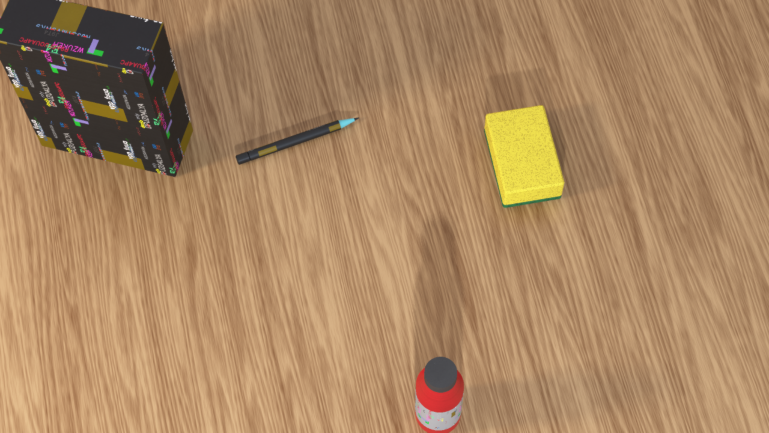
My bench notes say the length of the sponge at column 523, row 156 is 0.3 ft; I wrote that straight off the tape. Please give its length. 0.3 ft
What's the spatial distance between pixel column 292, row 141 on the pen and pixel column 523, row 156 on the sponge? 0.7 ft
